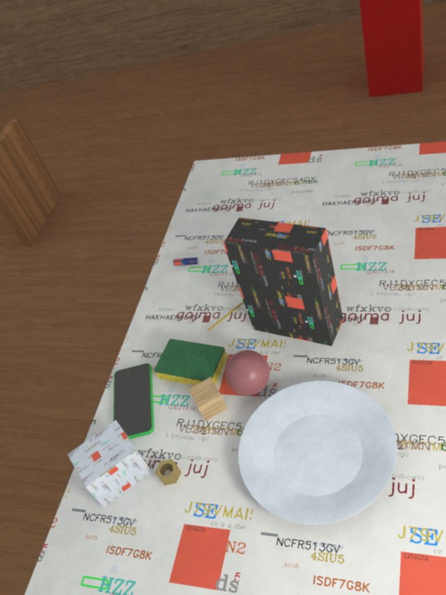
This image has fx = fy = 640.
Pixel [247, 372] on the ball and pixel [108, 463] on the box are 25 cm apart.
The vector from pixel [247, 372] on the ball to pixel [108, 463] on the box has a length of 25 cm.
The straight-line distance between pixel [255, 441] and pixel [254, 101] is 226.6 cm.
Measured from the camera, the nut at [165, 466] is 99.3 cm away.
